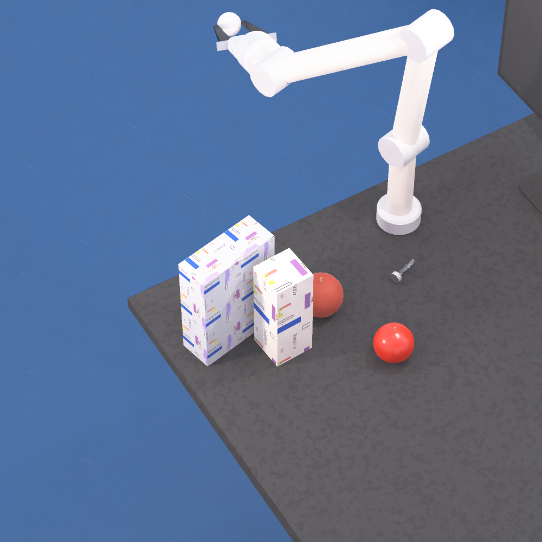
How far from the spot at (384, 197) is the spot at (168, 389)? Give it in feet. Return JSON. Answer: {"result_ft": 3.5}
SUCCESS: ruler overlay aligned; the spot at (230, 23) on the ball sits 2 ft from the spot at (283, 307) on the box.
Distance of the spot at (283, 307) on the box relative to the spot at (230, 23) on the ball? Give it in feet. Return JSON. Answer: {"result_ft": 2}
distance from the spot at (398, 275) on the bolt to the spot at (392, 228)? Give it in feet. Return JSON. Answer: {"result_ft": 0.3}
